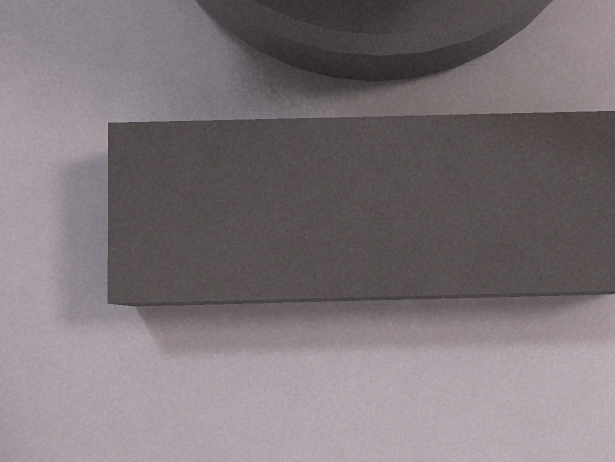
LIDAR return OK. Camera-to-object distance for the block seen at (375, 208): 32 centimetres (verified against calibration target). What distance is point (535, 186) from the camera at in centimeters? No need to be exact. About 32 centimetres.
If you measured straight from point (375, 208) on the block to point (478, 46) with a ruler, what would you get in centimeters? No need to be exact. About 7 centimetres.
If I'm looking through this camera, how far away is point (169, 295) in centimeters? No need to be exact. About 32 centimetres.
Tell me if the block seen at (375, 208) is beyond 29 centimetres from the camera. Yes.
